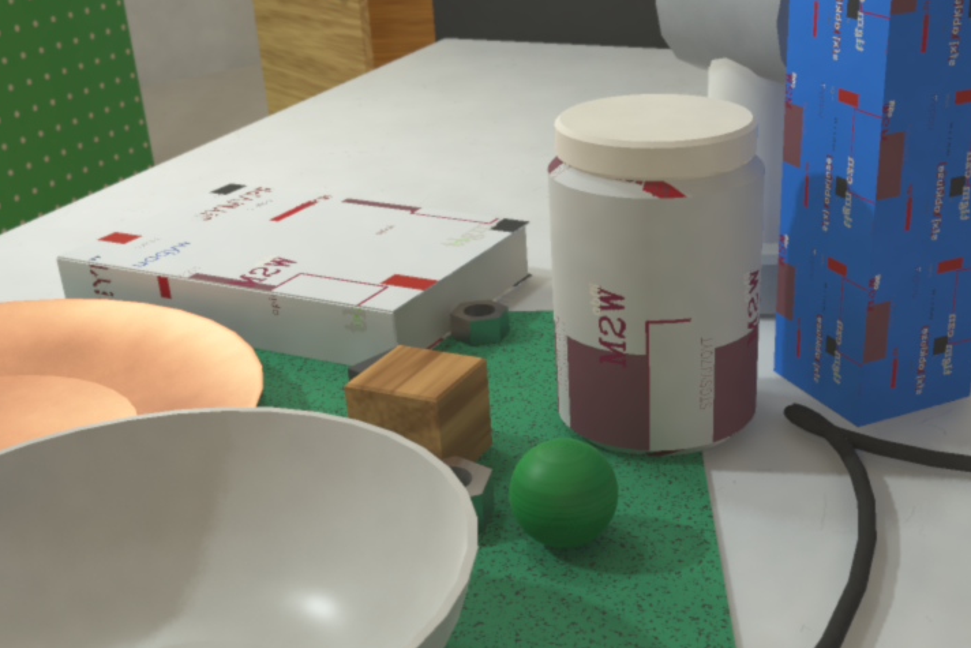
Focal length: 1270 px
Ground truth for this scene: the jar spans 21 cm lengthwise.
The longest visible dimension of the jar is 21 cm.
